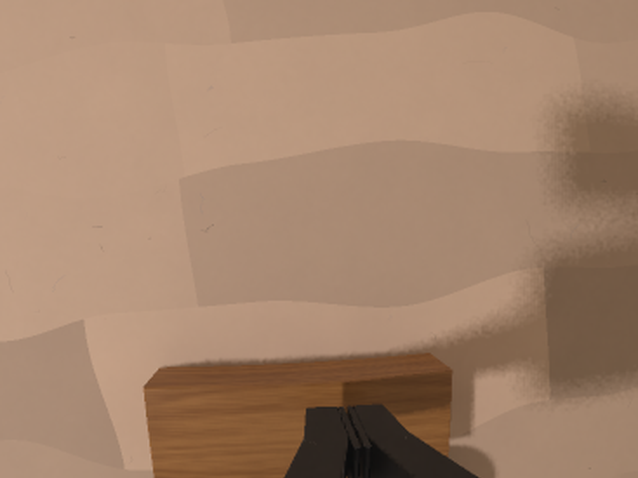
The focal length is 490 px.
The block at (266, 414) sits 6.2 in from the camera.
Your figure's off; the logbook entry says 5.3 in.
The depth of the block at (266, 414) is 5.3 in.
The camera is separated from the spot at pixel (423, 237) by 6.4 in.
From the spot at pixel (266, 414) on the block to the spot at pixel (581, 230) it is 5.1 in.
